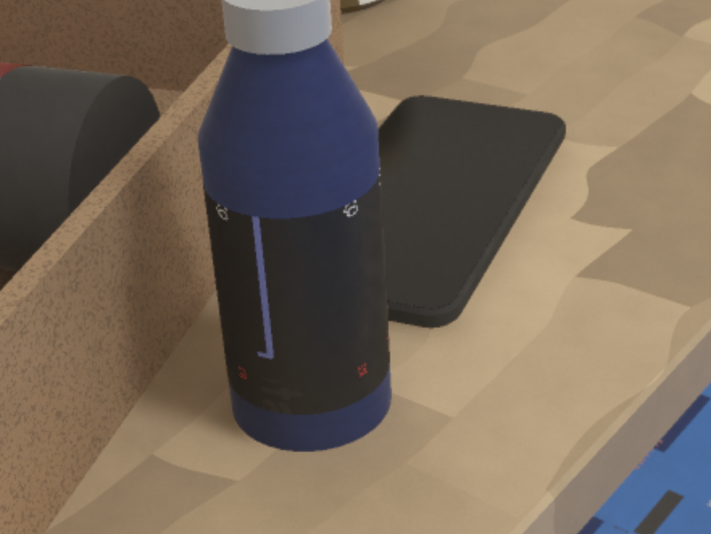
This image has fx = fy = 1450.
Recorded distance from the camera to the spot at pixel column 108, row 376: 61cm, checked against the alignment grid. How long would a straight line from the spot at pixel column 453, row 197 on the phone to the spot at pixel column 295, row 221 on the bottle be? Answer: approximately 22cm
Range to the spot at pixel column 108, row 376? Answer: 61cm
